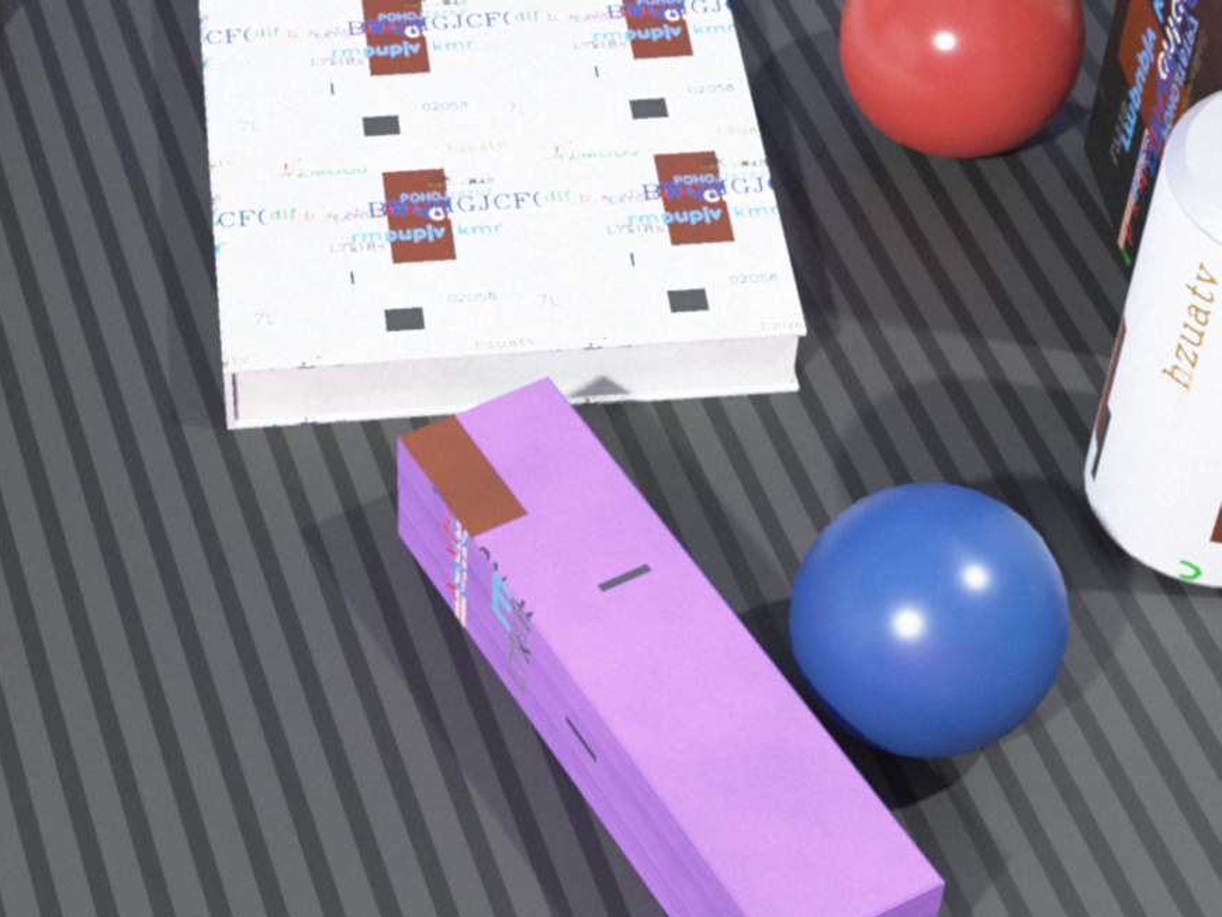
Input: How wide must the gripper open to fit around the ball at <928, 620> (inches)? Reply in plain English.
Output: For the ball at <928, 620>, the width is 2.5 inches.
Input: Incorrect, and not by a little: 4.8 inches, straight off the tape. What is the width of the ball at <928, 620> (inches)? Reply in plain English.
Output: In reality, the ball at <928, 620> is 4.8 inches wide.
